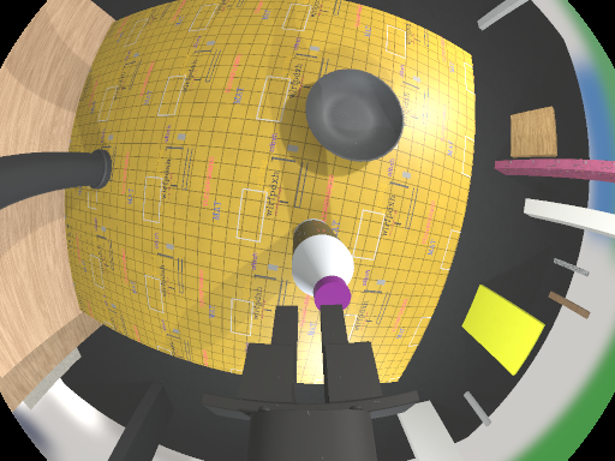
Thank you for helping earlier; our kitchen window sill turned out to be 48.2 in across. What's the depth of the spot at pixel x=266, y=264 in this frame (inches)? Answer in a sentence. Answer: The range from the camera to the spot at pixel x=266, y=264 is 14.9 in.
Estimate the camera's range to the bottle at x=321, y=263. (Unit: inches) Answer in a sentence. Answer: The range from the camera to the bottle at x=321, y=263 is 7.7 in.
